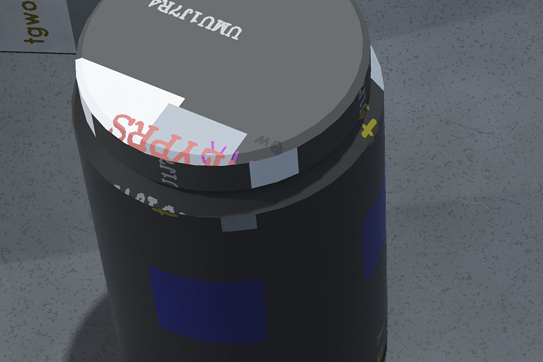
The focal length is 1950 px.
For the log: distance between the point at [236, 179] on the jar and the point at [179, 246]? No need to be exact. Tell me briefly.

I get 3cm.

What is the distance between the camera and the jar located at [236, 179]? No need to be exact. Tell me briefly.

Maybe 52cm.

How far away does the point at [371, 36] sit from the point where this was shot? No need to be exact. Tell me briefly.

74cm from the camera.

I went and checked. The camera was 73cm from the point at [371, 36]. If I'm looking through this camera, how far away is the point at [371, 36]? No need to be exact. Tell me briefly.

It's 73cm away.

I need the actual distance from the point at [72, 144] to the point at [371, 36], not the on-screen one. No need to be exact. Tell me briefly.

I get 12cm.

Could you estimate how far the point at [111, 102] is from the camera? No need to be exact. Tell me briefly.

53cm from the camera.

